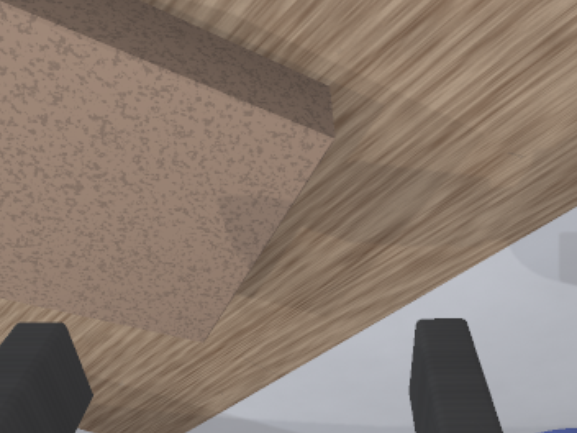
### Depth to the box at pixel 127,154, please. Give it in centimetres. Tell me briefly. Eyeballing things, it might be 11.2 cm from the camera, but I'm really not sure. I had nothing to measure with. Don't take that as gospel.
I'd say 14.2 cm.

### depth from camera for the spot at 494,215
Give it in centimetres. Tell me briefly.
Maybe 20.2 cm.

